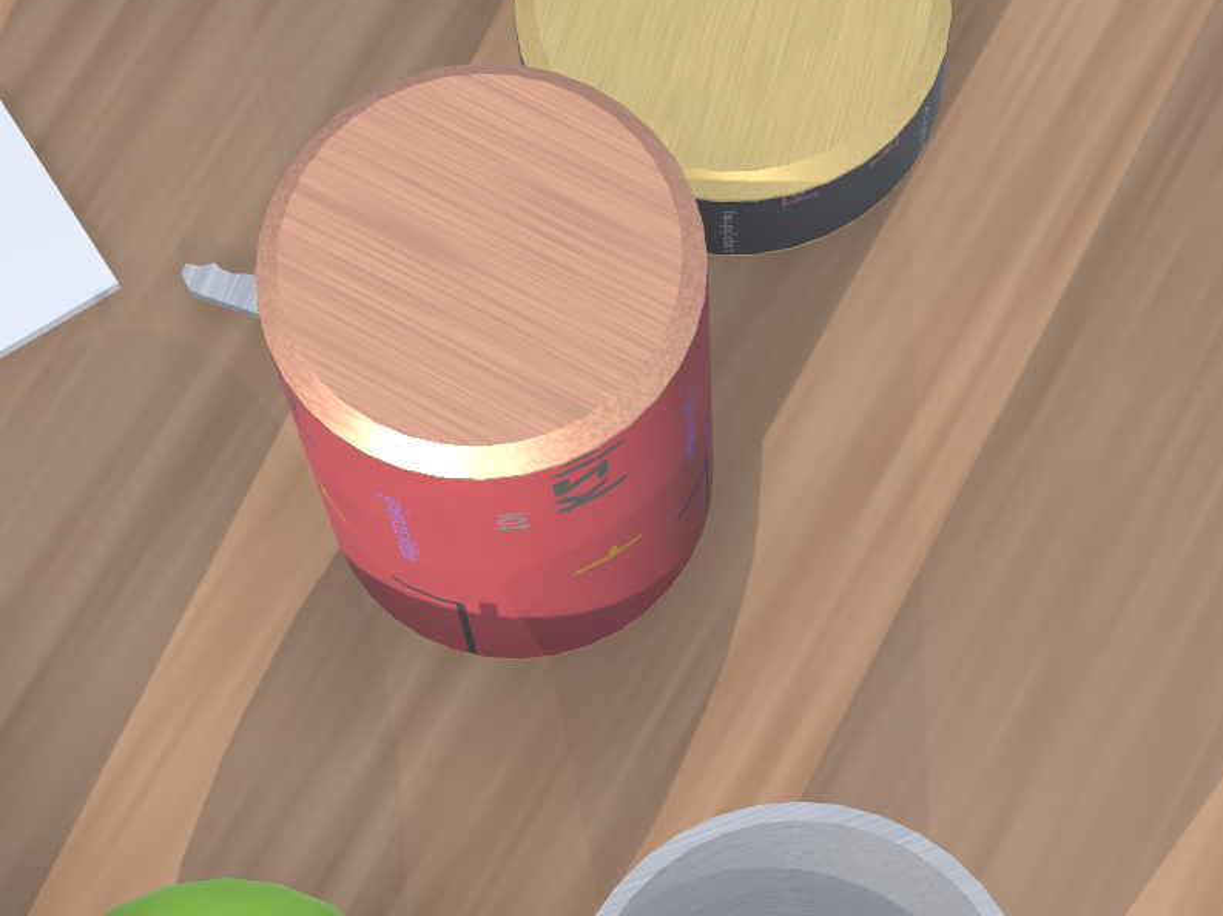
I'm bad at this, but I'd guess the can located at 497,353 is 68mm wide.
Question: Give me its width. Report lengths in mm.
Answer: 73

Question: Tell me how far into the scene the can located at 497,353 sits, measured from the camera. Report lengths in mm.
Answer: 533

